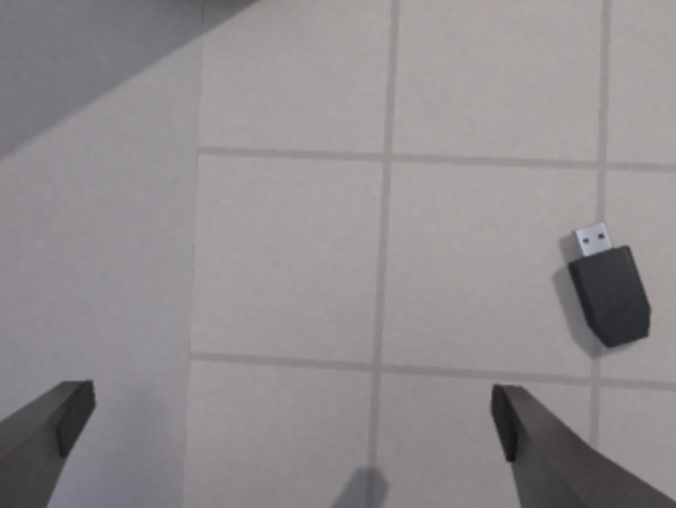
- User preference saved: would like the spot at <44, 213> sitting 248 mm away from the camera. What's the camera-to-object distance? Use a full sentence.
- The z-distance from the camera to the spot at <44, 213> is 187 mm.
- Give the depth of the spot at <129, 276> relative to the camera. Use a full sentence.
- The depth at the spot at <129, 276> is 184 mm.
